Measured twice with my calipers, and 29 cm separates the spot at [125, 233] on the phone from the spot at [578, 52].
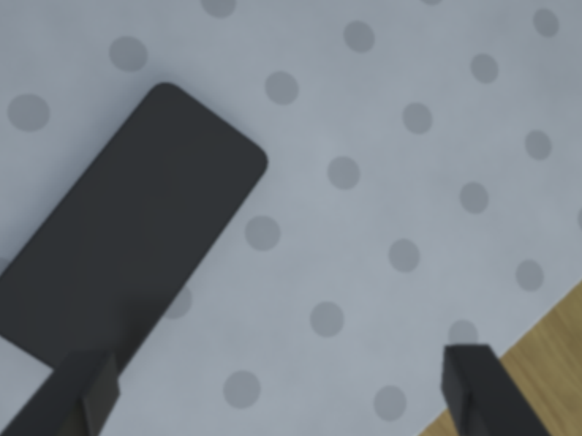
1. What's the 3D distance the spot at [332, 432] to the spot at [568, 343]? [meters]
1.023 m.
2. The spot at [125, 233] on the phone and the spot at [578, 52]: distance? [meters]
0.29 m.
